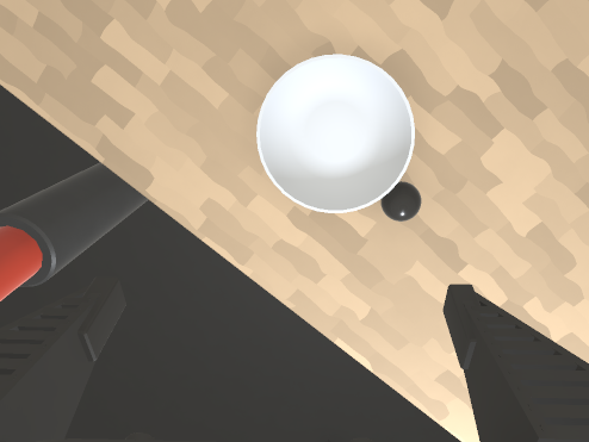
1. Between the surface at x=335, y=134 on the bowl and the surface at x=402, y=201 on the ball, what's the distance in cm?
9.3
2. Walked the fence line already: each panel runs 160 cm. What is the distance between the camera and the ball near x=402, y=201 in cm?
42.1
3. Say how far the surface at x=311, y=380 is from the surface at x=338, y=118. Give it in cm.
132.2
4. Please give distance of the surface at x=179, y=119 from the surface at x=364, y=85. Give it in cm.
18.5
